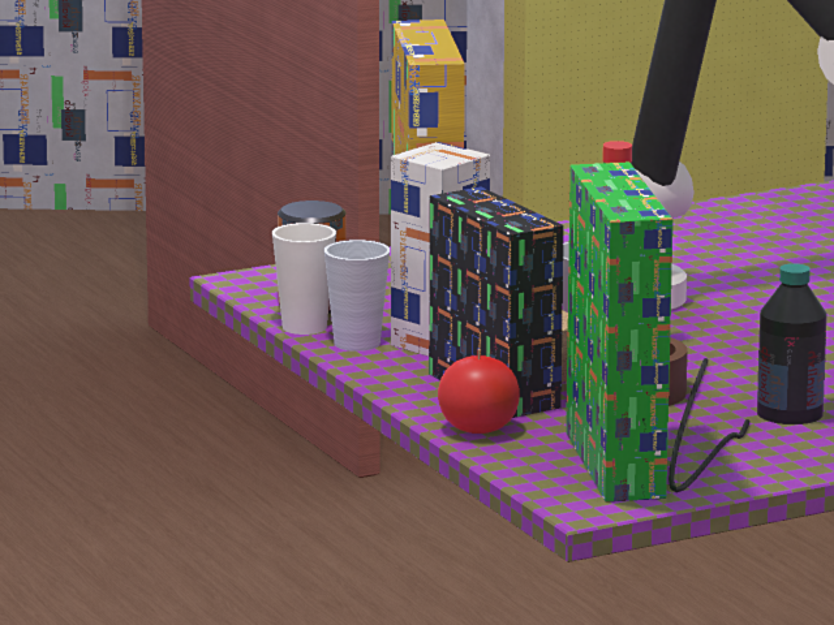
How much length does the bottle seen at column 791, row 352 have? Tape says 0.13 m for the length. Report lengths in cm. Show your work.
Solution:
Actual span = 13.0 cm (from the question)
There's nothing to calculate: the length is 13.0 cm.
